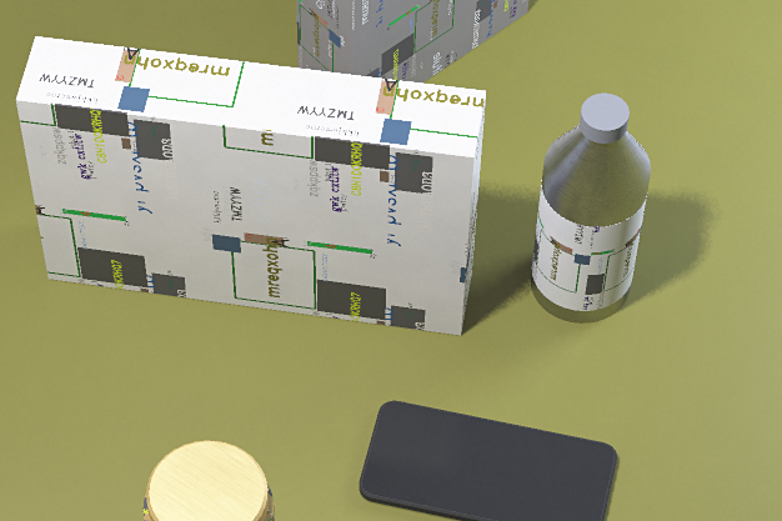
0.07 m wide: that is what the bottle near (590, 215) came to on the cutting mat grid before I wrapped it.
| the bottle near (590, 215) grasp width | 0.07 m |
